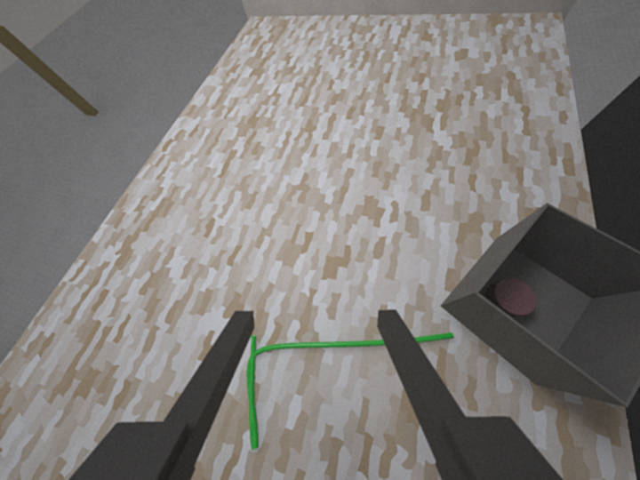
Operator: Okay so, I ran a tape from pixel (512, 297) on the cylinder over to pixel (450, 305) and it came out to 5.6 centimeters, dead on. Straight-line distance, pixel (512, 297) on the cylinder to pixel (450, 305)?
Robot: From what you told me, 5.6 centimeters.
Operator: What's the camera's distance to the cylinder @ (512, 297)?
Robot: It's 21 centimeters away.
